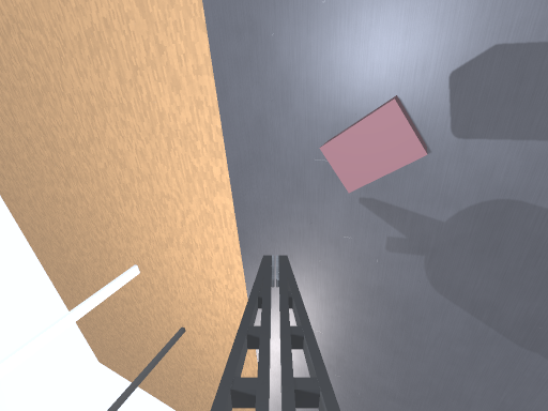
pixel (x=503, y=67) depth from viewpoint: 195 millimetres
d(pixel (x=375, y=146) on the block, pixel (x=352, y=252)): 144 millimetres
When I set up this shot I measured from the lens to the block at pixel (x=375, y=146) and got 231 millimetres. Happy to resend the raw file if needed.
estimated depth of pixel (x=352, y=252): 324 millimetres
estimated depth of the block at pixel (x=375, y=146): 231 millimetres
